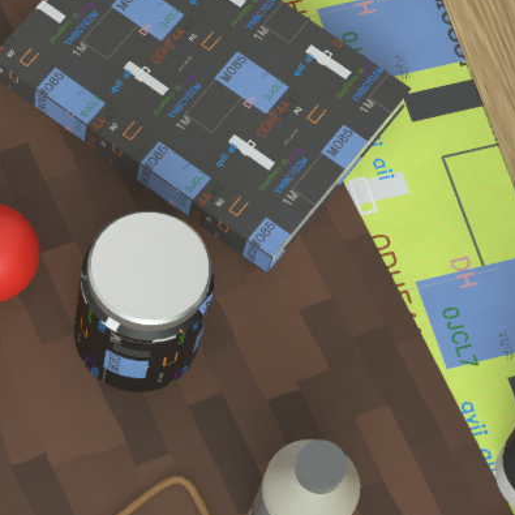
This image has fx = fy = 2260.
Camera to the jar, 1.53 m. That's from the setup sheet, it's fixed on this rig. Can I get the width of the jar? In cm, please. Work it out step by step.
Depth ≈ 153.0 cm (your figure)
Opposite edges: (80, 288), (207, 314)
Apparent span = √((207 − 80)² + (314 − 288)²) = 130 px
True span = depth × apparent span ÷ focal length = 153.0 × 130 ÷ 2260 = 8.8 cm
